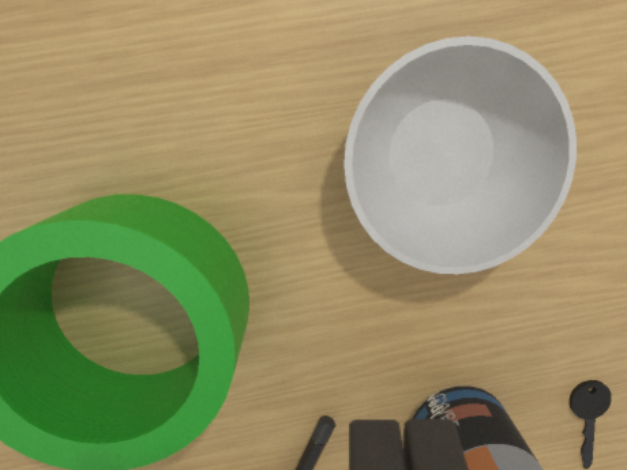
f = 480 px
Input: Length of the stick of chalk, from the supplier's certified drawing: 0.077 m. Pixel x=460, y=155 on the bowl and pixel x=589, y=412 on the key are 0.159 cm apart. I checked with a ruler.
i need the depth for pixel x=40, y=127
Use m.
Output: 0.21 m
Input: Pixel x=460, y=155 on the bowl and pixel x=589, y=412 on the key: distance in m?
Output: 0.159 cm can't be right. It looks like about 0.159 m.
